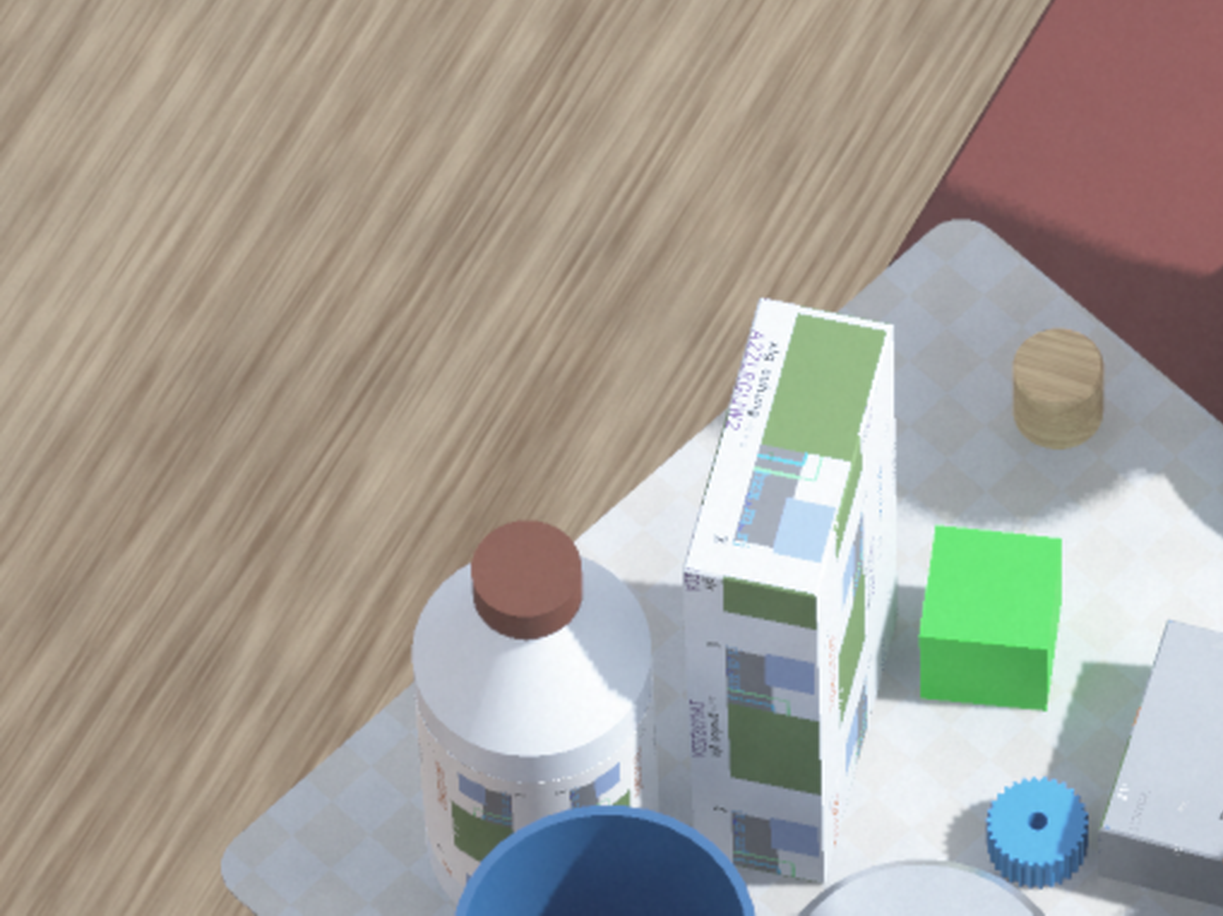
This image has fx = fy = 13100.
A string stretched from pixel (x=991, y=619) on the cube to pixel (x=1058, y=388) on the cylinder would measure 8 cm.
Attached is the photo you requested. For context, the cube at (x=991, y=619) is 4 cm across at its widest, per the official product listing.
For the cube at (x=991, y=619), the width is 4 cm.
